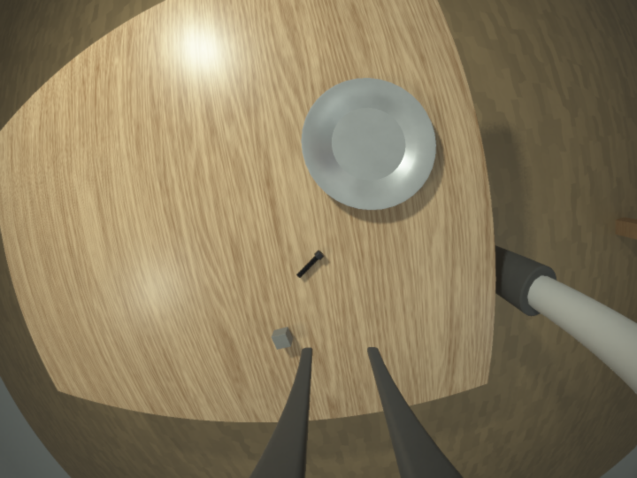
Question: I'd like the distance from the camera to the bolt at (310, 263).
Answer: 37.4 centimetres

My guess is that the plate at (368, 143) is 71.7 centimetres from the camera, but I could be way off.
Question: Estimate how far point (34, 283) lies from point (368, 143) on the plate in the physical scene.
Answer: 82.7 centimetres

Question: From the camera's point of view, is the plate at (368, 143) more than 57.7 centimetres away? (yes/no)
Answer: no

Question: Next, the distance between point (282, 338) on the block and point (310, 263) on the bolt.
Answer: 11.9 centimetres

